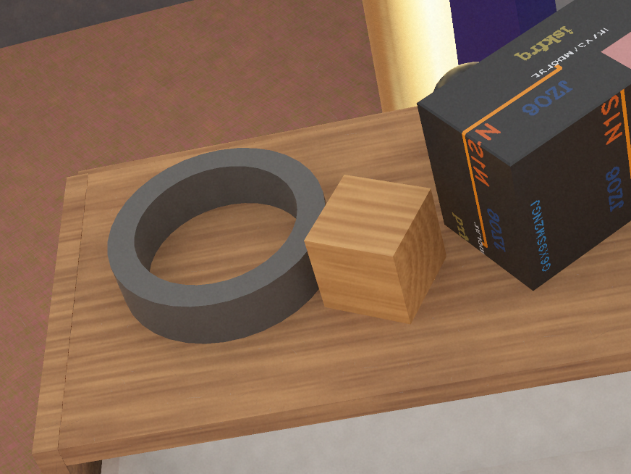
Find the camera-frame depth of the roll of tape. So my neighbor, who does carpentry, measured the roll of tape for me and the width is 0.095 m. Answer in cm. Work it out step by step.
Actual span ≈ 9.5 cm (as stated)
Edge pixels: (117, 283), (321, 210)
Apparent span = √((321 − 117)² + (283 − 210)²) = 217 px
Focal length ≈ 1590 px
Depth = focal length × actual span ÷ apparent span = 1590 × 9.5 ÷ 217 = 69.6 cm
